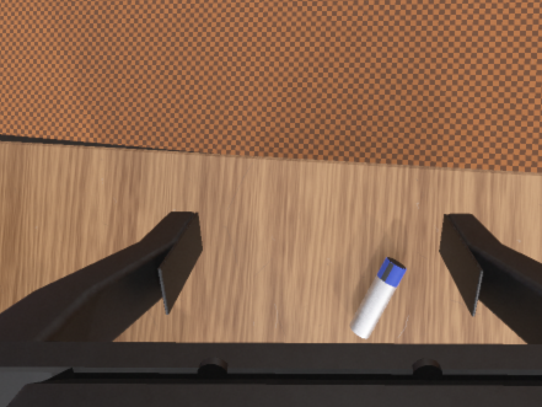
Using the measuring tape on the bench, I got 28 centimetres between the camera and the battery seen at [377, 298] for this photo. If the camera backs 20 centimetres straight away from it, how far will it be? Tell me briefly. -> It works out to 48 centimetres.
